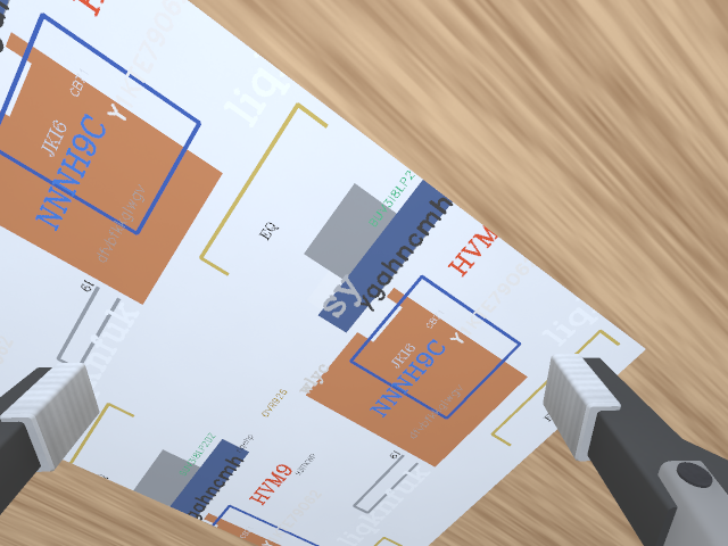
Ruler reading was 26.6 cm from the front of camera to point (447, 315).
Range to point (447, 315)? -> 26.6 cm.
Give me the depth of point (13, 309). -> 25.6 cm.
